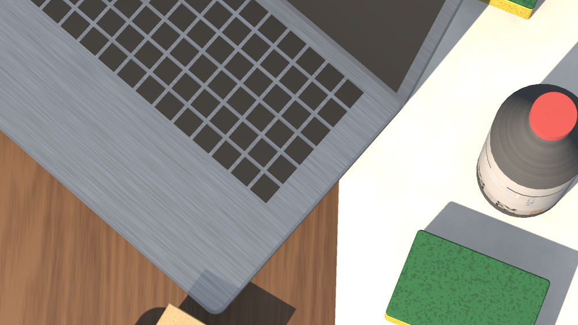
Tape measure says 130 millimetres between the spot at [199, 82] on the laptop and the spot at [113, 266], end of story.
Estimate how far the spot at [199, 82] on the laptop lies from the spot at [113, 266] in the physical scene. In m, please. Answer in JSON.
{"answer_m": 0.13}

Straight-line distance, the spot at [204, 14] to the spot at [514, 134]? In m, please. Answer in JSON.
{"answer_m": 0.25}

